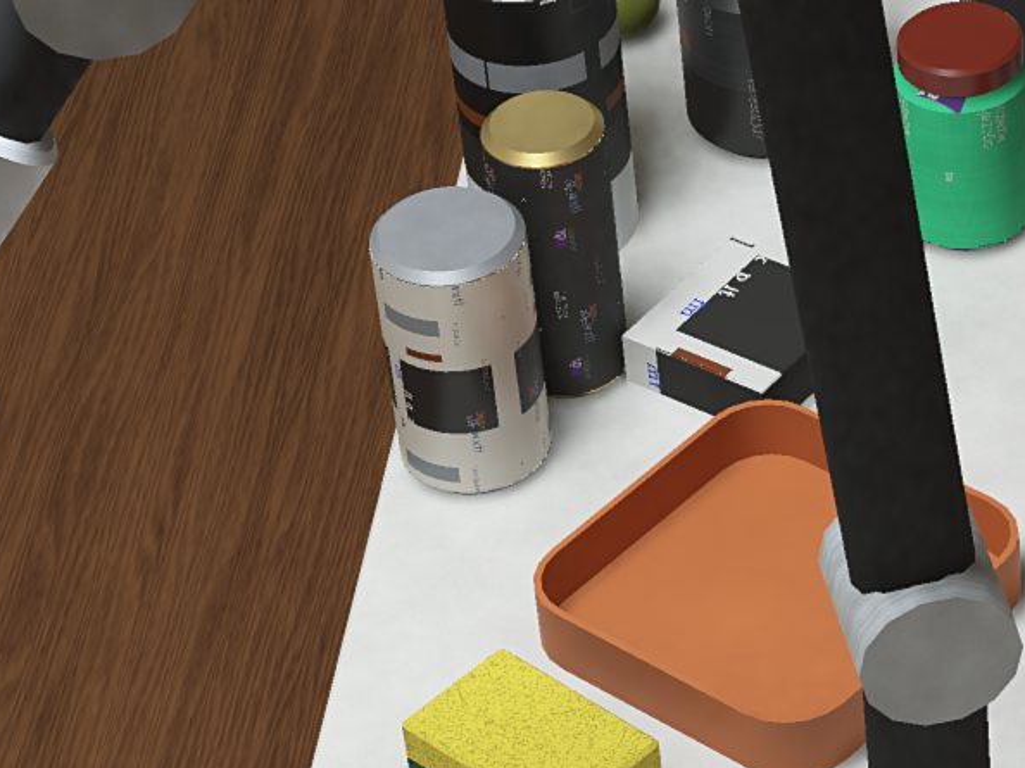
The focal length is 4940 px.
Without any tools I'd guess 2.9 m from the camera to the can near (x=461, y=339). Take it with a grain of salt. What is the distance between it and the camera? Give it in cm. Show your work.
Actual size ≈ 13.2 cm
Endpoints: (441, 189), (479, 492)
Apparent size = √((479 - 441)² + (492 - 189)²) = 305 px
Distance from the camera = focal length × actual size / apparent size = 4940 × 13.2 / 305 = 213.8 cm
